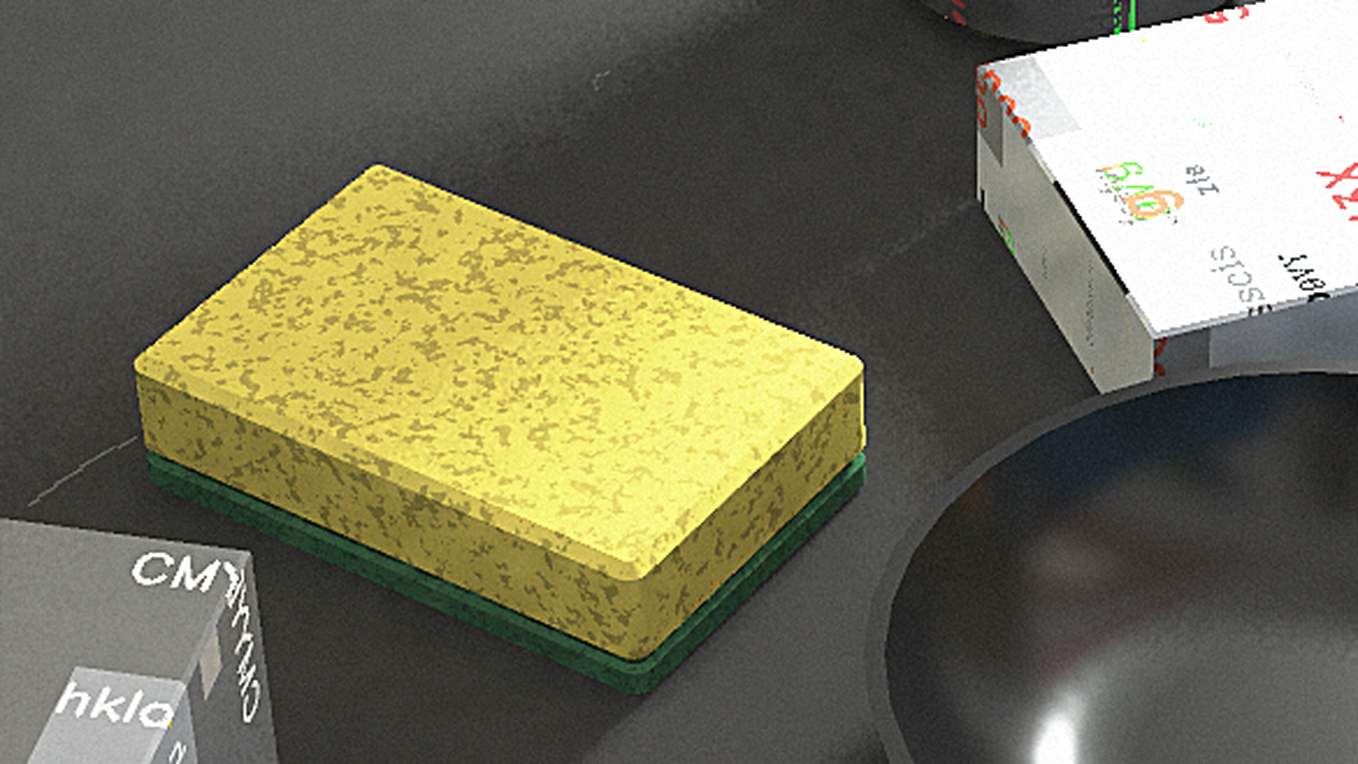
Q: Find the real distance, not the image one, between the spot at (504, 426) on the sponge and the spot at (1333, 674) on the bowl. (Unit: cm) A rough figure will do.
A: 13 centimetres
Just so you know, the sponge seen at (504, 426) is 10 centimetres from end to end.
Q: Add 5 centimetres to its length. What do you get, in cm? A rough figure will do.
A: 15 centimetres
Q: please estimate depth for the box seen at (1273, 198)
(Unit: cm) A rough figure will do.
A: 85 centimetres
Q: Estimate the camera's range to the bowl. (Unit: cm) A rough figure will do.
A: 80 centimetres
